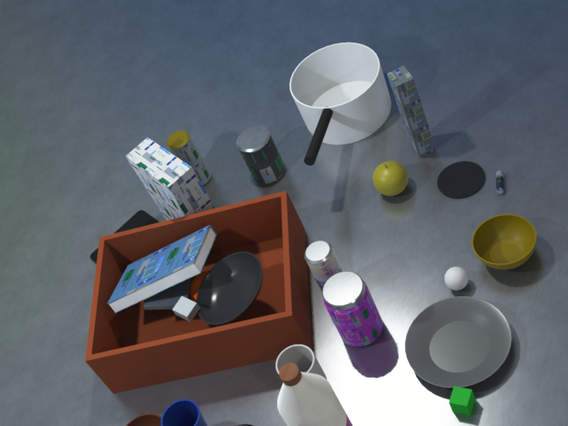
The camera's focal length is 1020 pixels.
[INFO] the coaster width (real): 0.09 meters.
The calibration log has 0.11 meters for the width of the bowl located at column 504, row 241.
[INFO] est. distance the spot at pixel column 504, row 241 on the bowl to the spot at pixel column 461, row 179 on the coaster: 0.18 meters.
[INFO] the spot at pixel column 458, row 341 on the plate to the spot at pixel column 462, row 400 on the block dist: 0.13 meters.
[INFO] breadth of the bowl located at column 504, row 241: 0.11 meters.
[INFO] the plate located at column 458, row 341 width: 0.18 meters.
